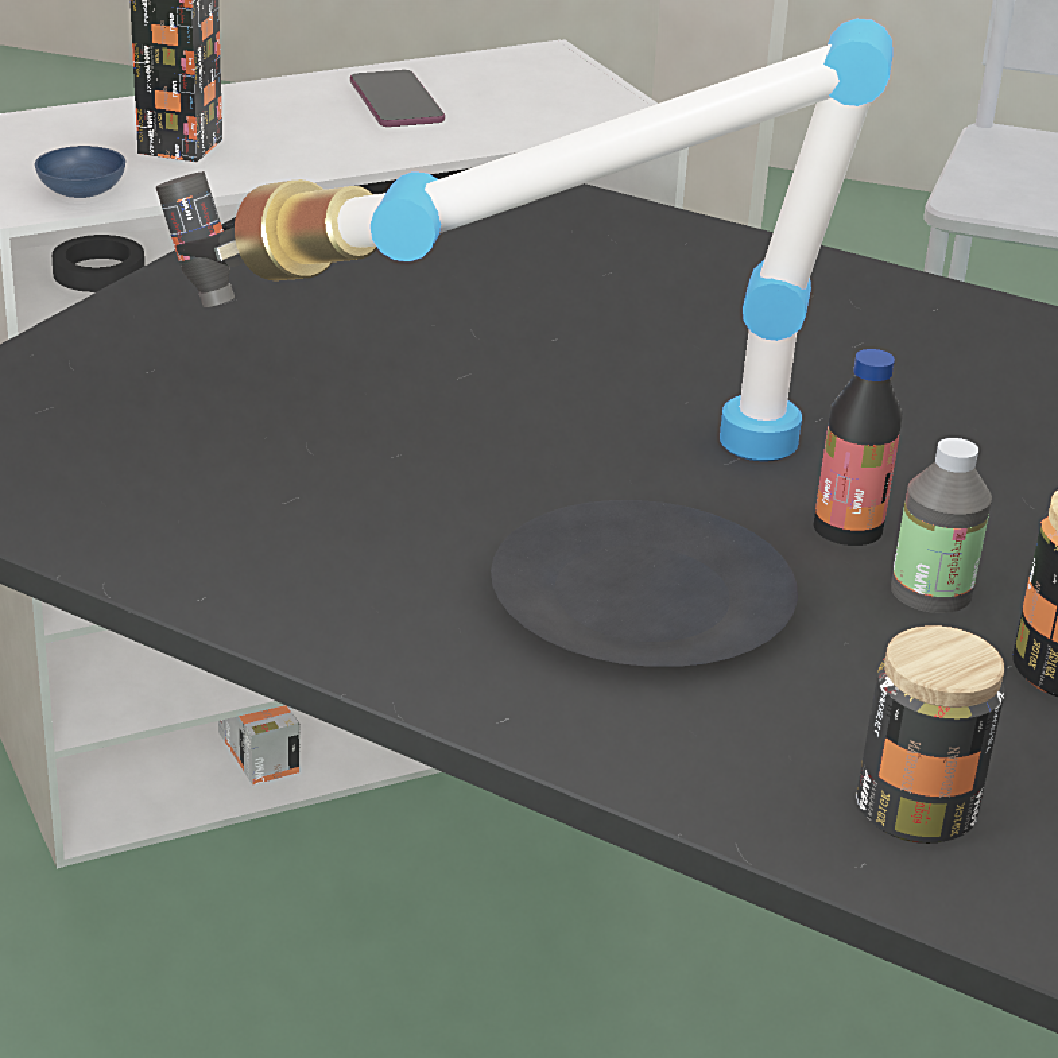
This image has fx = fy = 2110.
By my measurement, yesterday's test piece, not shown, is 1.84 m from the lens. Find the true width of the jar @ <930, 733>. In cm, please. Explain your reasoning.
Distance from the camera ≈ 137.2 cm
Opposite edges: (870, 721), (991, 747)
Apparent size = √((991 − 870)² + (747 − 721)²) = 124 px
Physical size = distance from the camera × apparent size ÷ focal length = 137.2 × 124 ÷ 2110 = 8.1 cm
